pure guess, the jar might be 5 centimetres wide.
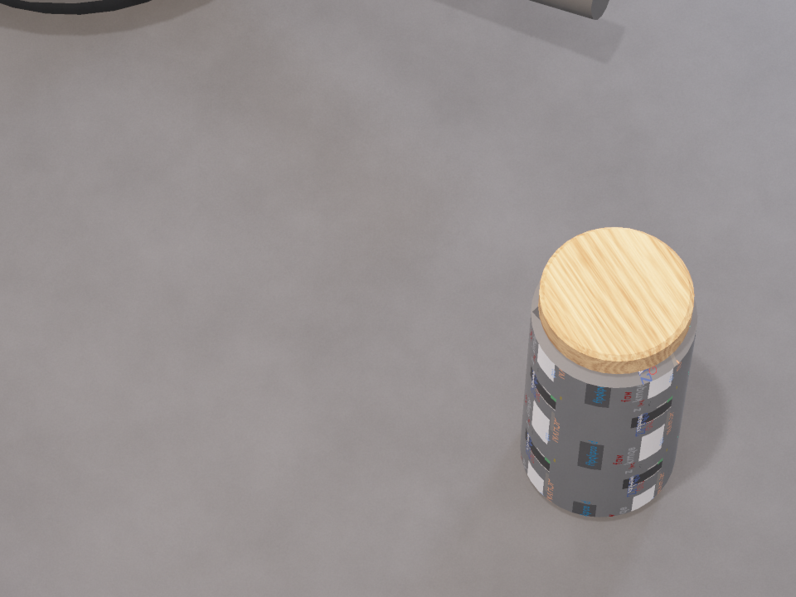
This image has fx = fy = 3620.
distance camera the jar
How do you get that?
Physical size: about 6.9 cm
Opposite edges: (527, 364), (688, 379)
Apparent size = sqrt((688 - 527)^2 + (379 - 364)^2) = 162 px
Distance from the camera = focal length * physical size / apparent size = 3620 * 6.9 / 162 = 154.2 cm
